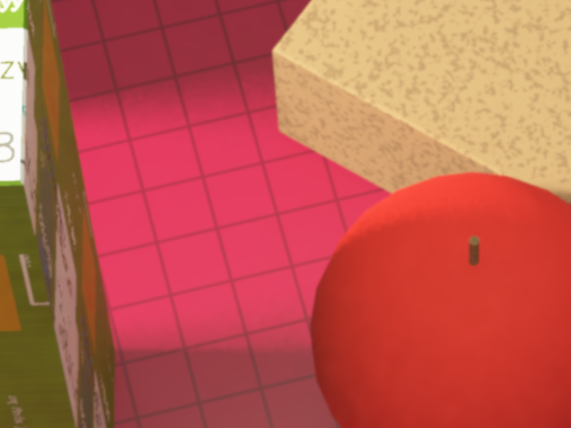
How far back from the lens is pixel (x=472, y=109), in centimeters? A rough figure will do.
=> 87 cm
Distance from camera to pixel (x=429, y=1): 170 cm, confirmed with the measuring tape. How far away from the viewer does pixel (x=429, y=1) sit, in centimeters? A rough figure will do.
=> 170 cm
